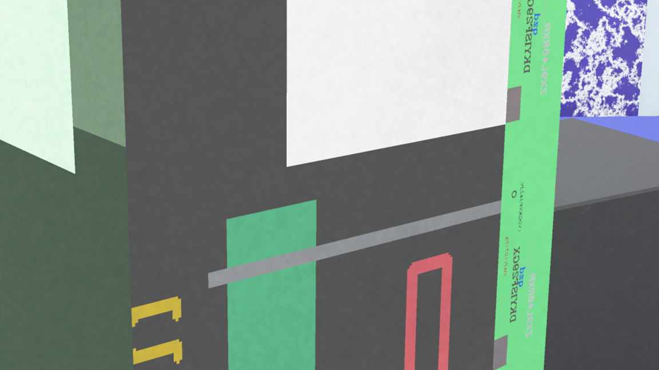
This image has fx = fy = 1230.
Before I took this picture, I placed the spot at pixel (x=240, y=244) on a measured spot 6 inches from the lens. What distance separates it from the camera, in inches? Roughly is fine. 6
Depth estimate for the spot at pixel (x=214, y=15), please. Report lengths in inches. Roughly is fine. 6
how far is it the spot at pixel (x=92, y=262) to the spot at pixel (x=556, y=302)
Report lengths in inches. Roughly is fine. 10
